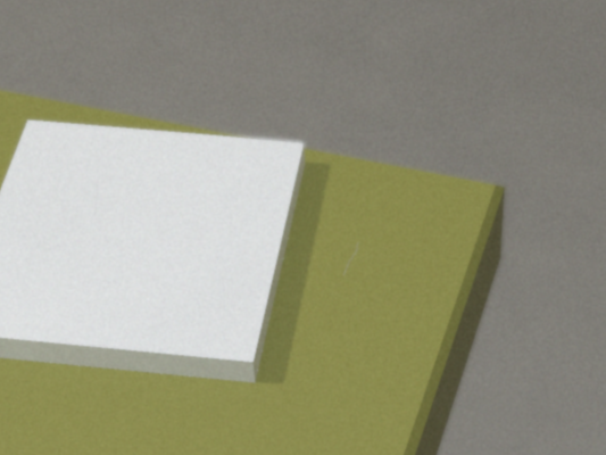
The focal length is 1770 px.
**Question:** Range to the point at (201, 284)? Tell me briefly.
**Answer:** That's 40 centimetres.

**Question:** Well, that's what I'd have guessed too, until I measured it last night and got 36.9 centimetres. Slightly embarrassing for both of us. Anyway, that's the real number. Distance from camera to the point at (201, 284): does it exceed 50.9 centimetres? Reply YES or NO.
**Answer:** NO.

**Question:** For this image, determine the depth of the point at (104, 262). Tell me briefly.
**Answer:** The depth is 37.5 centimetres.

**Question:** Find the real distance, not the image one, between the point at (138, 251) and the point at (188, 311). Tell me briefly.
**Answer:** I get 2 centimetres.

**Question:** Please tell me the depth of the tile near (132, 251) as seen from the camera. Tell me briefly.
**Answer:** The camera is 37.6 centimetres from the tile near (132, 251).

